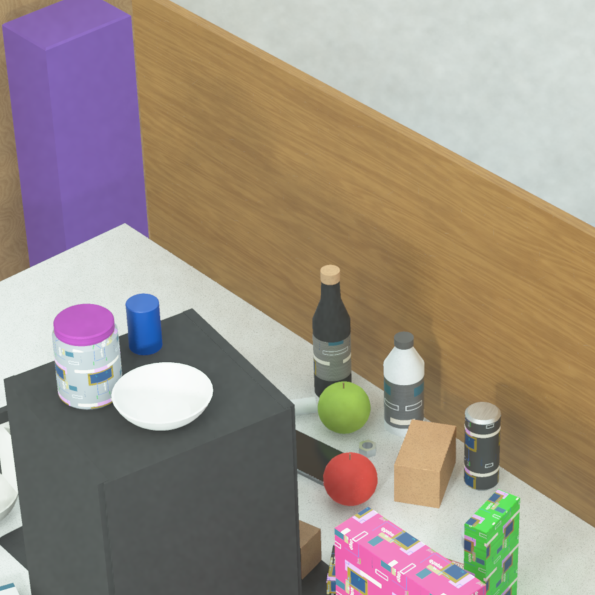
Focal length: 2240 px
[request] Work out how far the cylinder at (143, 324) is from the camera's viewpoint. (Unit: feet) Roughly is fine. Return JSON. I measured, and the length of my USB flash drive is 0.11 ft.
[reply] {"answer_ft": 10}
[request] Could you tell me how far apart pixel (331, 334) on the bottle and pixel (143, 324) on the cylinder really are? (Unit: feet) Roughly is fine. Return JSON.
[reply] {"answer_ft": 2}
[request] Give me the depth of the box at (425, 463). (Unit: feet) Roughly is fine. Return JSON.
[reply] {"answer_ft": 11}
